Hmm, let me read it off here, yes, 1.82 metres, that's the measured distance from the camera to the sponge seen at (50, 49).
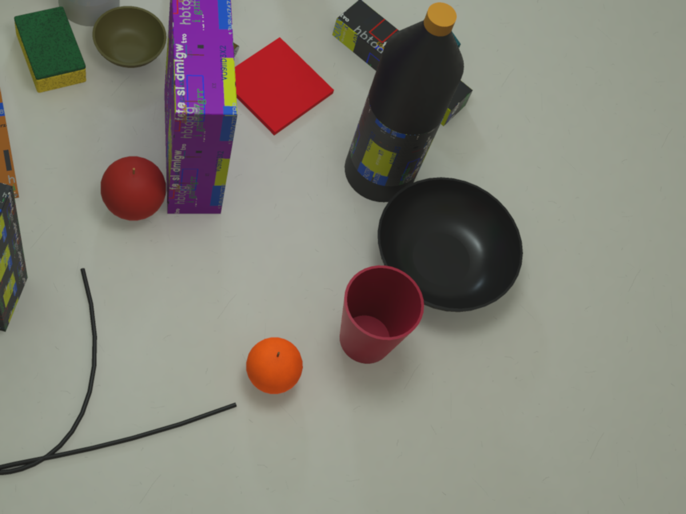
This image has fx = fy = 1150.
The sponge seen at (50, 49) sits 1.82 metres from the camera.
